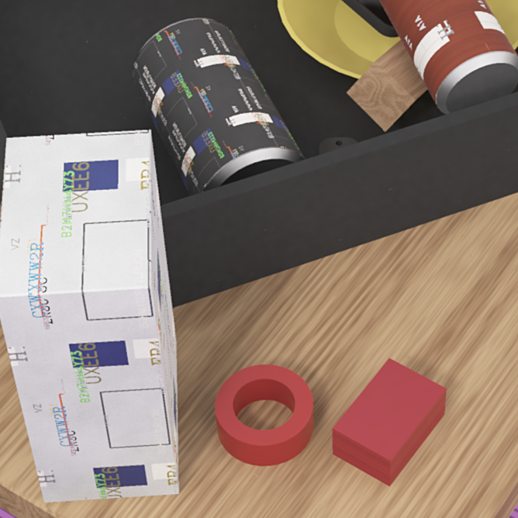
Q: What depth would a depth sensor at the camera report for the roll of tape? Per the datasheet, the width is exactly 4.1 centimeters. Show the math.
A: True size = 4.1 cm (from the question)
Edges: (216, 416), (313, 413)
Size in the image = √((313 - 216)² + (416 - 413)²) = 97 px
Focal length ≈ 1750 px
Distance from the camera = focal length · true size / size in the image = 1750 · 4.1 / 97 = 74.0 cm
